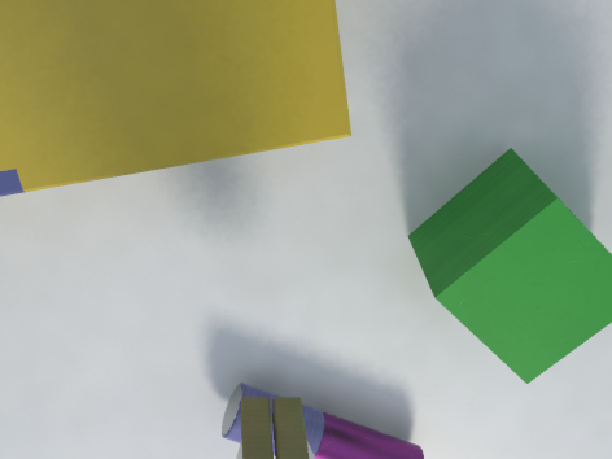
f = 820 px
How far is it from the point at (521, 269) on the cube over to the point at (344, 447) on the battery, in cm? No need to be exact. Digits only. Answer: 7
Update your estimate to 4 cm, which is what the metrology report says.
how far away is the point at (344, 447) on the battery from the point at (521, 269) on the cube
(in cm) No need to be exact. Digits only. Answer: 4
